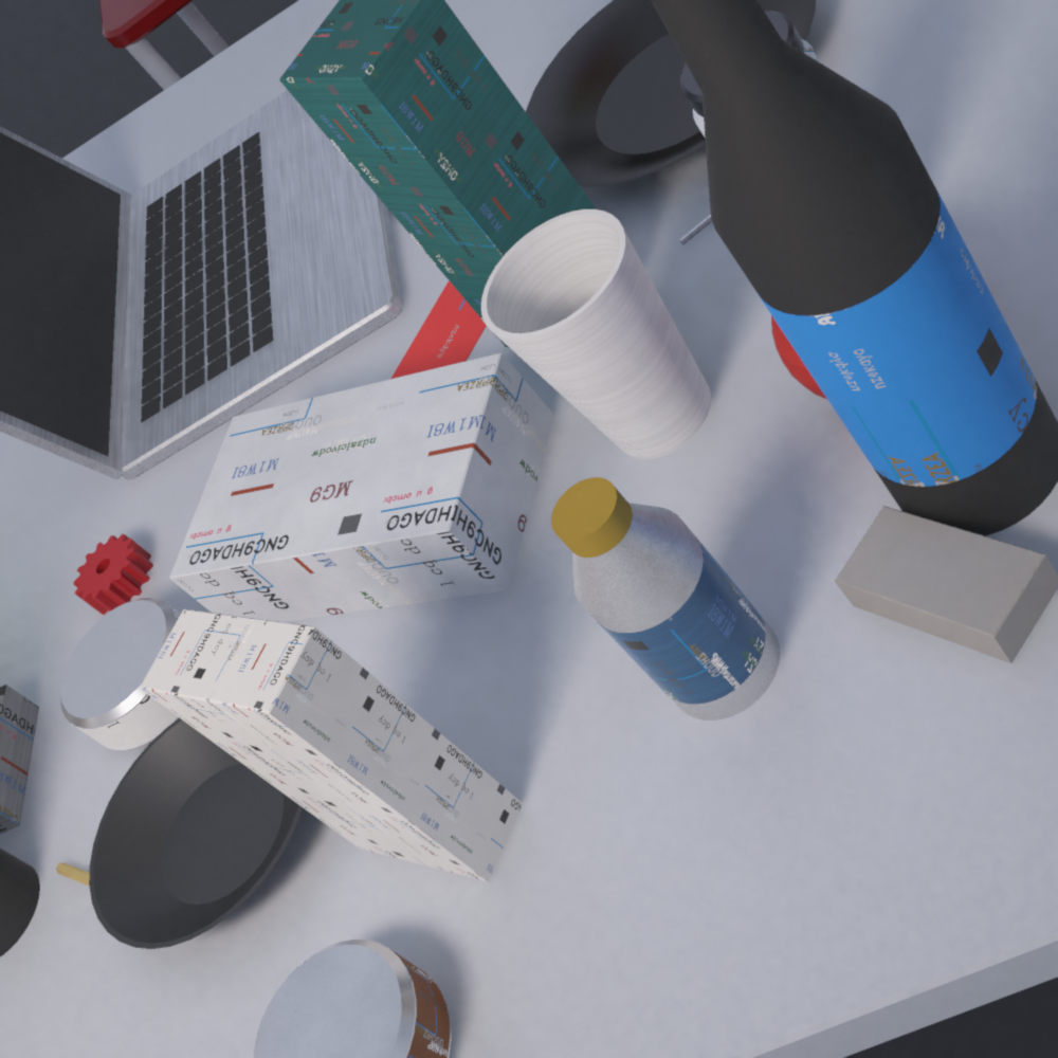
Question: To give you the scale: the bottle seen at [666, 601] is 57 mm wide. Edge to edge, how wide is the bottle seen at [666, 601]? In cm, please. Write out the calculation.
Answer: True size = 5.7 cm, as given
Answer: 5.7 cm
